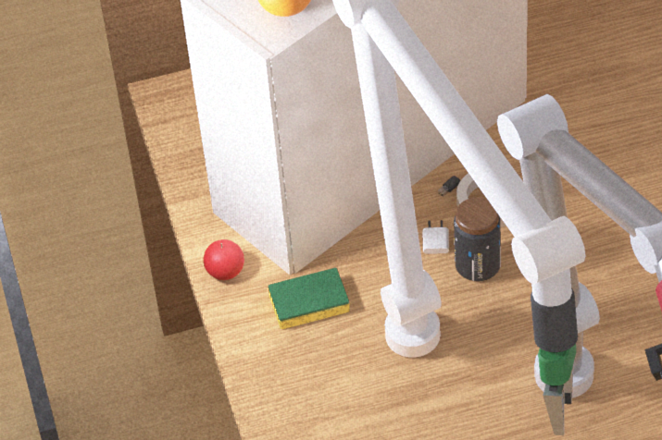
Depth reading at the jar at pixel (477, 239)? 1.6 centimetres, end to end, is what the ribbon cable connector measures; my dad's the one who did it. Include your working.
Real span: about 6.8 cm
Endpoints: (455, 238), (500, 238)
Span in pixels = 500 - 455 = 45 px
Focal length: about 2310 px
Depth = focal length * real span / span in pixels = 2310 * 6.8 / 45 = 349.1 cm
